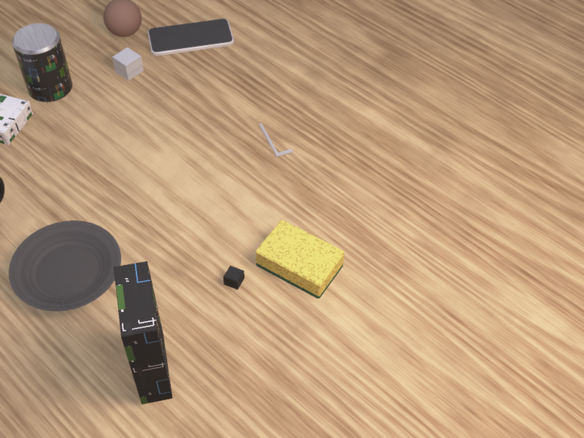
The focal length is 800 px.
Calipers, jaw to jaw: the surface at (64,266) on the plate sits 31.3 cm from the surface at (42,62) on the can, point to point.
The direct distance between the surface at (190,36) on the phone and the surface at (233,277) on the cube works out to 47.9 cm.
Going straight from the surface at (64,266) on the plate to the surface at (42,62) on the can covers 31.3 cm.
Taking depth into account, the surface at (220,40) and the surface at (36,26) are 28.3 cm apart.
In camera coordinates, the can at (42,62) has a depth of 112.4 cm.
